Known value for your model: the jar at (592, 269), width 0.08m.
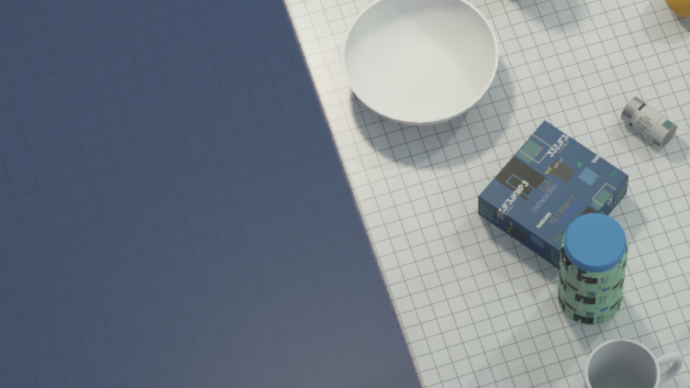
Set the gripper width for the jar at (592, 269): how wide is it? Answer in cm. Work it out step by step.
True span = 8.0 cm (as stated)
There's nothing to calculate: the width is 8.0 cm.
